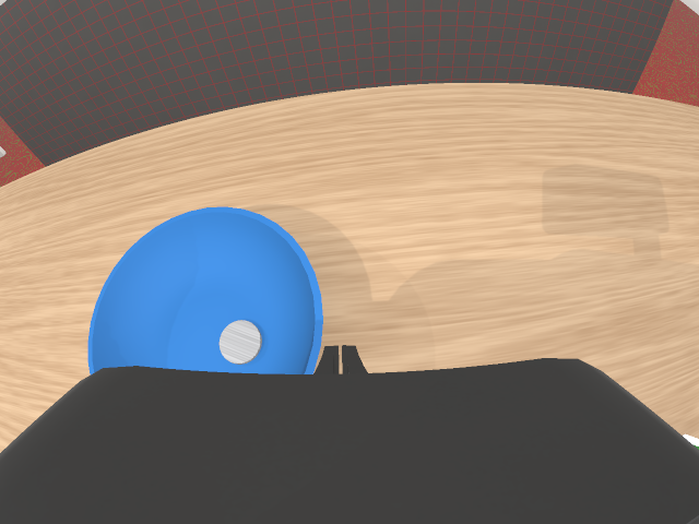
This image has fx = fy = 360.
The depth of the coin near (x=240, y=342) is 14.9 centimeters.
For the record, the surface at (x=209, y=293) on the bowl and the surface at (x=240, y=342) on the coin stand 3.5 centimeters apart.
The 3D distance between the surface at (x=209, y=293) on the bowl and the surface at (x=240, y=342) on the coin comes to 3.5 centimeters.
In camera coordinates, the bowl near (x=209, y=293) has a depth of 17.8 centimeters.
